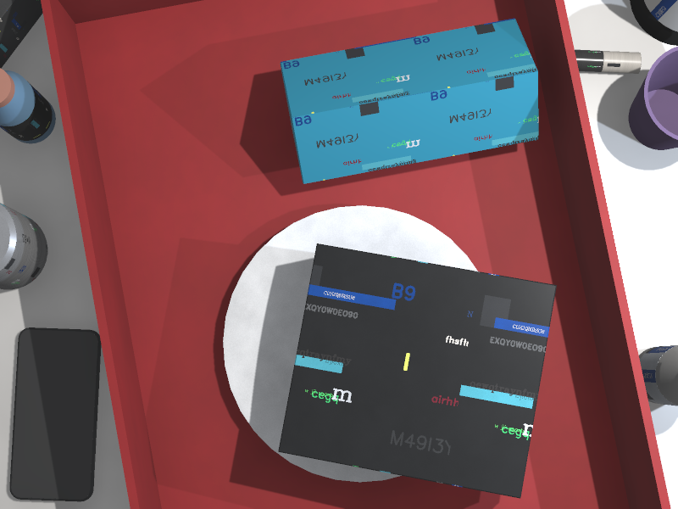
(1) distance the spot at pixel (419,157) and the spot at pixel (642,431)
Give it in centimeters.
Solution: 28.1
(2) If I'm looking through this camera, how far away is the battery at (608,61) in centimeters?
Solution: 112.4
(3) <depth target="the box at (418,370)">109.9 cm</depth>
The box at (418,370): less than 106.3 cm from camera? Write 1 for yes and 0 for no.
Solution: 0
